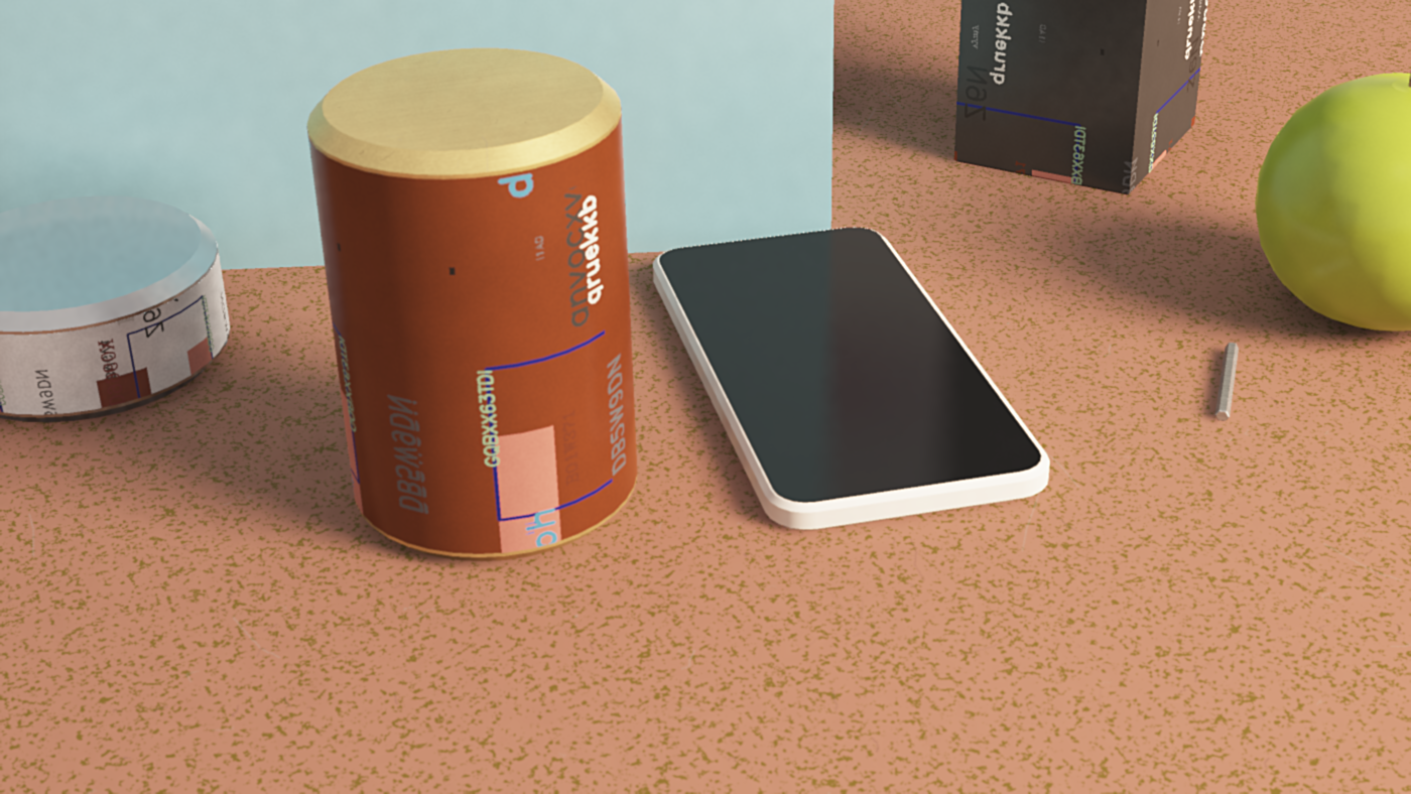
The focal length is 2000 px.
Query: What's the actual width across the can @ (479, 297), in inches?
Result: 2.8 in
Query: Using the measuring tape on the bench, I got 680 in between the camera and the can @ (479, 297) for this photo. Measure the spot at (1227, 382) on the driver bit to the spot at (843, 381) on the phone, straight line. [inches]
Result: 4.3 in
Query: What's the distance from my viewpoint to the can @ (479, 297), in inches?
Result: Roughly 18 in. The 680 in figure must have the wrong number or unit.
